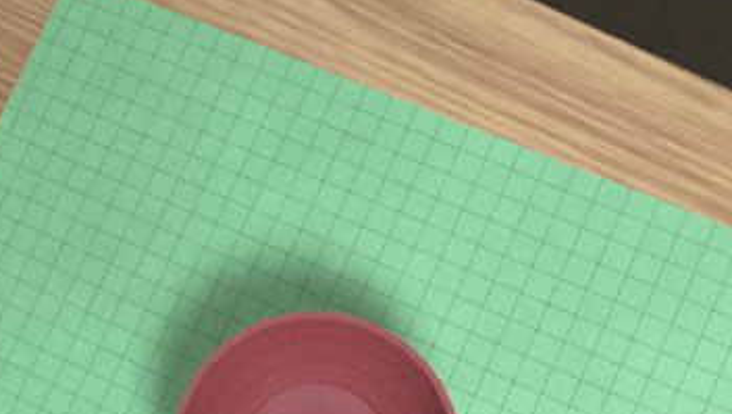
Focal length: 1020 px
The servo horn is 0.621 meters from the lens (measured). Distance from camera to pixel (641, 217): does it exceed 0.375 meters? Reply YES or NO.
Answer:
YES
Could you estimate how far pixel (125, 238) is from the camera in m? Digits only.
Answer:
0.454
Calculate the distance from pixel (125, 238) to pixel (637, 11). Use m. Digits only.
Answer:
0.715
